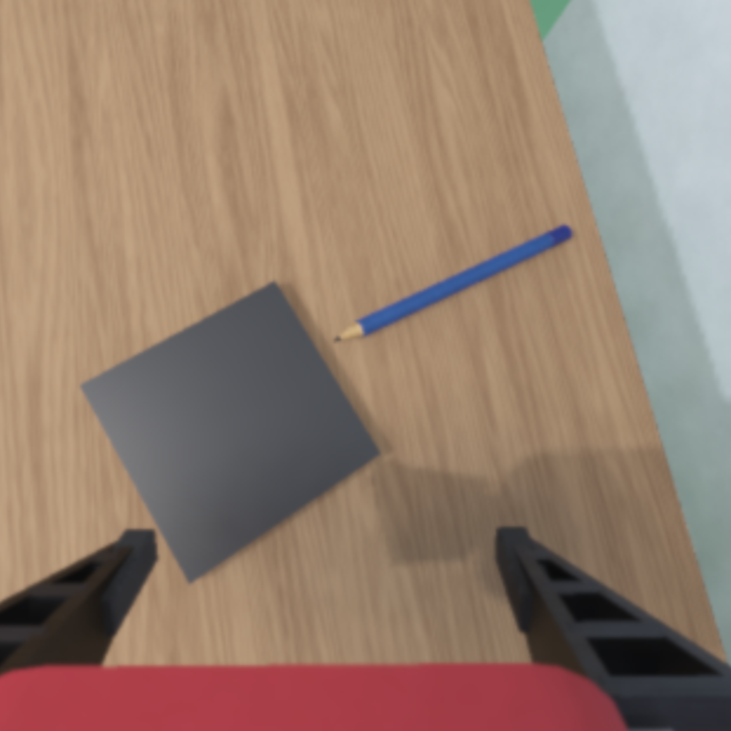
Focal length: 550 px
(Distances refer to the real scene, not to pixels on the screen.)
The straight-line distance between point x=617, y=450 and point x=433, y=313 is 101 mm.
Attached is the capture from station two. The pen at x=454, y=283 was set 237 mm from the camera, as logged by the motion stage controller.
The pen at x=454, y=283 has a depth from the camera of 237 mm.
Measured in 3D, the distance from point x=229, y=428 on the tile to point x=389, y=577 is 84 mm.
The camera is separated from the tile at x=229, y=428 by 213 mm.
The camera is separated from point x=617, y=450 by 248 mm.
